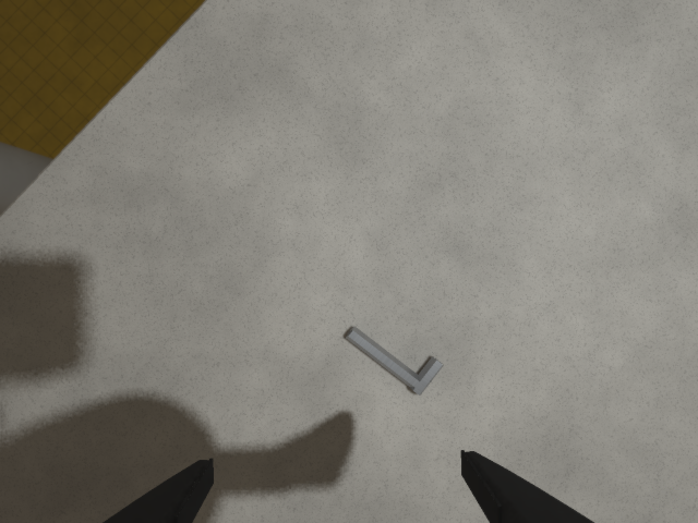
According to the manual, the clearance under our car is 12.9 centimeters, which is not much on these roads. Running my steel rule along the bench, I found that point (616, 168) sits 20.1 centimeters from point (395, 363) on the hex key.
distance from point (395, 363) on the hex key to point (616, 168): 20.1 centimeters
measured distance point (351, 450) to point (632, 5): 35.6 centimeters
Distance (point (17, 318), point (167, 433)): 12.3 centimeters
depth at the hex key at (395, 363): 29.4 centimeters
